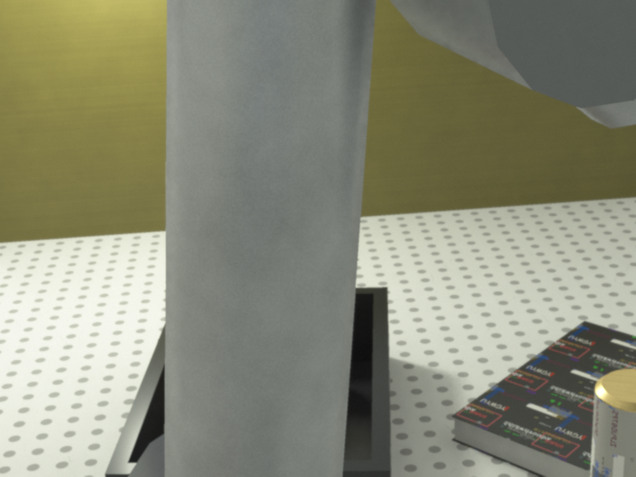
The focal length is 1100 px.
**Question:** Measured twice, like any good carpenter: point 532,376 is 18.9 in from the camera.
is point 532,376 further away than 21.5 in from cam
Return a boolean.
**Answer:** False

